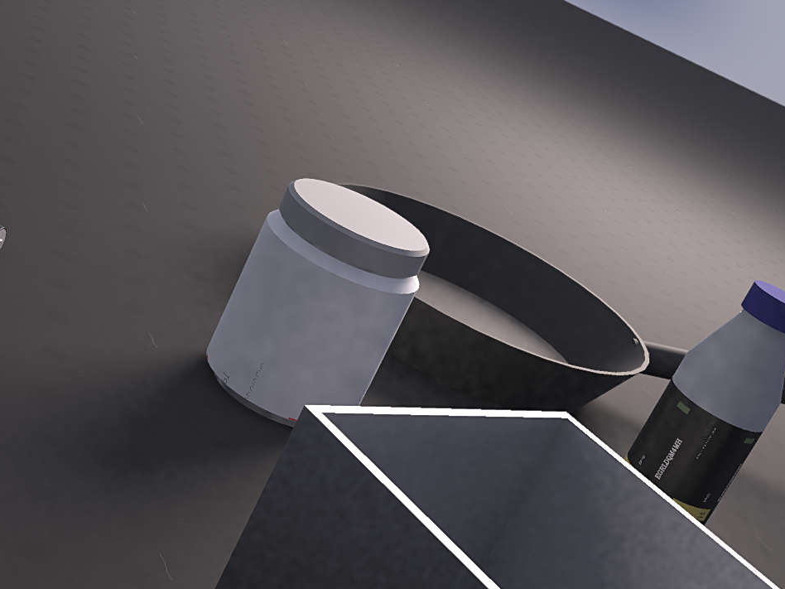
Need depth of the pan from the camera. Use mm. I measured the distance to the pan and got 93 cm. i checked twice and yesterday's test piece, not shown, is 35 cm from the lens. 930 mm
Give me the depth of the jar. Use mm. 593 mm
